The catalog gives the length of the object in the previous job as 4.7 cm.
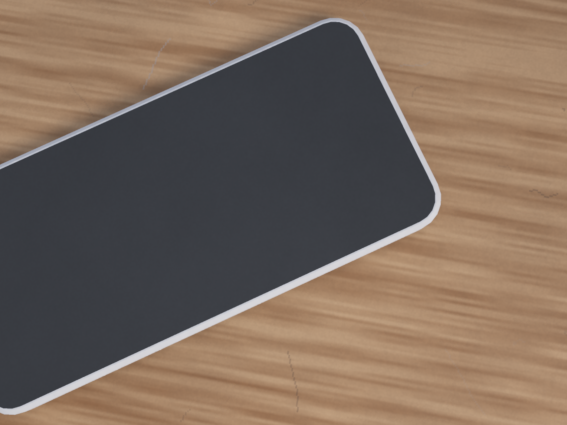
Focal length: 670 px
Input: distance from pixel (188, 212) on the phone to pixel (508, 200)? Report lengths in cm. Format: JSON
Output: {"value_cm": 10.3}
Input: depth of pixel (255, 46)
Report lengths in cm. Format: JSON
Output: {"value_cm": 22.9}
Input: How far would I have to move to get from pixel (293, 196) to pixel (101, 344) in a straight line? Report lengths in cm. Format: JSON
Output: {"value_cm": 7.5}
